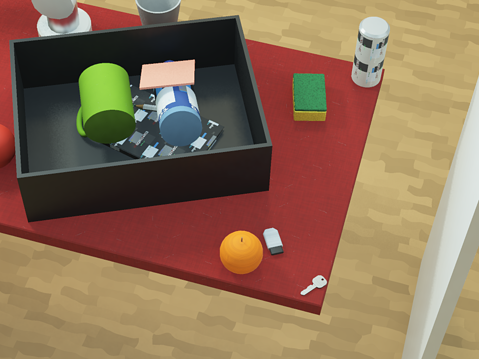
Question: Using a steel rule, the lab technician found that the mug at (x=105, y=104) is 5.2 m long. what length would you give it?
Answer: About 0.14 m, going by the photo. Is 5.2 m a typo?

